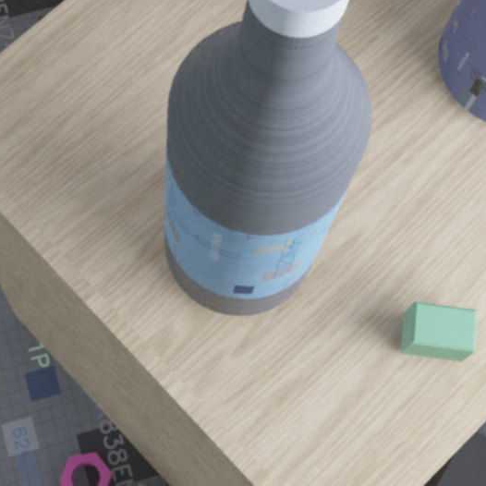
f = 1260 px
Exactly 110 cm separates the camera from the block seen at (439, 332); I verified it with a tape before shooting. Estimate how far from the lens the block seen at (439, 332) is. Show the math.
Depth: about 110.0 cm (from the question)
No estimate is needed, so the answer is 110.0 cm.
